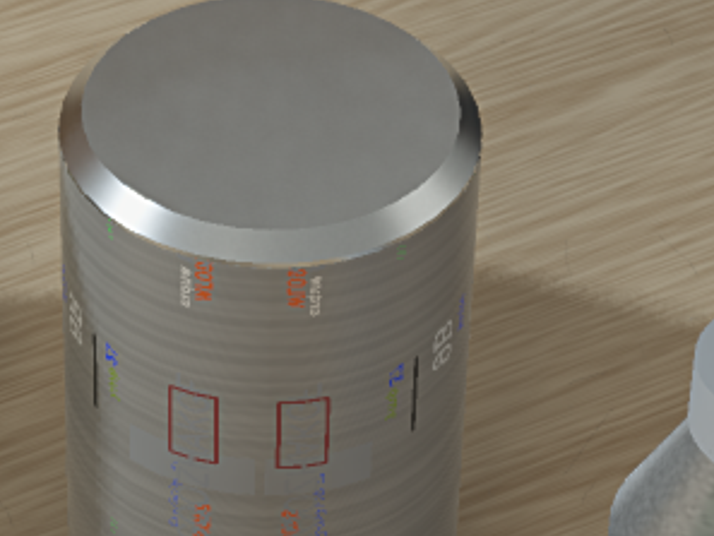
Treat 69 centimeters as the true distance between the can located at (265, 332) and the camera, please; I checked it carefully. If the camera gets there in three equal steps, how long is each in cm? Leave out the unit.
23
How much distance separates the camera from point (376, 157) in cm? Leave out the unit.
69.6
